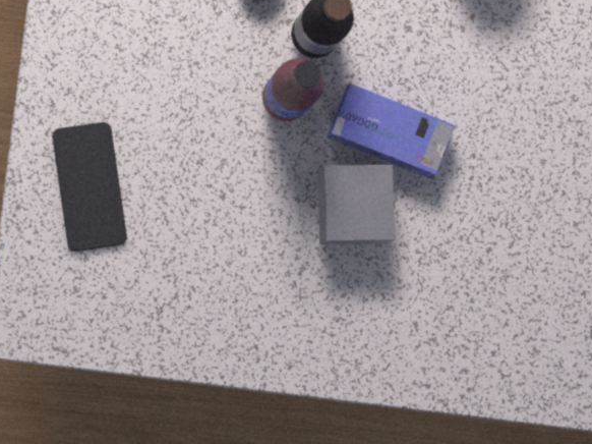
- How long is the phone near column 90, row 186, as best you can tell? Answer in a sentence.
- Along its longest axis, the phone near column 90, row 186 measures 15 centimeters.
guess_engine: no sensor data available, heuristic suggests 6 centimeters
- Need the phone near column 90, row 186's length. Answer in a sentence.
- The overall length of the phone near column 90, row 186 works out to 15 centimeters.
